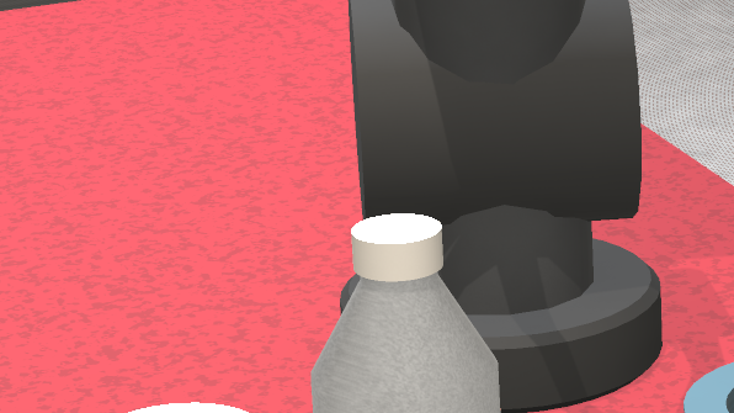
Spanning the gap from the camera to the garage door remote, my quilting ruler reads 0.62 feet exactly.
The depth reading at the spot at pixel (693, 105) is 14 feet.
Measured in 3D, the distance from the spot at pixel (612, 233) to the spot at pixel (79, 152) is 1 foot.
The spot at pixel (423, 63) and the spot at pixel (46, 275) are 1 foot apart.
